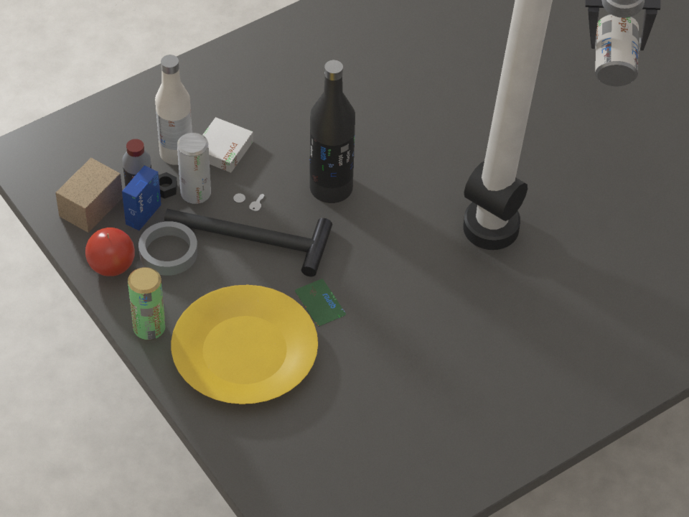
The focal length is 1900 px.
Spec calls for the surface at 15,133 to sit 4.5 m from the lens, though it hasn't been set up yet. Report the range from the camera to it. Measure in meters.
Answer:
3.4 m
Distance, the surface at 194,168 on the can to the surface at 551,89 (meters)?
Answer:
0.7 m
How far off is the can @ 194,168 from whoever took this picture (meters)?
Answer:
3.2 m
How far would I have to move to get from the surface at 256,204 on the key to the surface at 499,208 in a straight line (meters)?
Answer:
0.4 m
